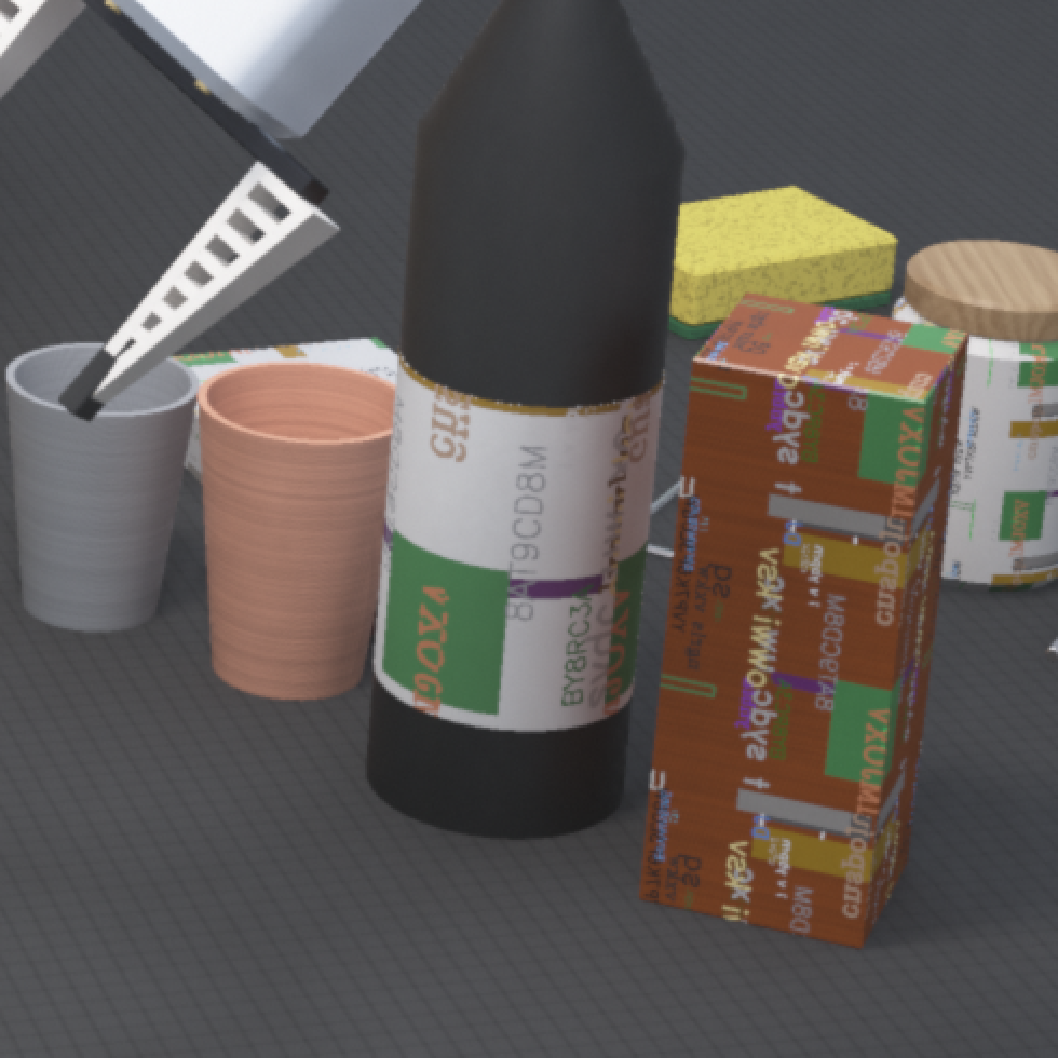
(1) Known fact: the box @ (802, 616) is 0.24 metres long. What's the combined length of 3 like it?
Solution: 0.72 metres
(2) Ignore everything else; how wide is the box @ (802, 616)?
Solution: 0.11 metres
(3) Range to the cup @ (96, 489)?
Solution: 2.08 metres
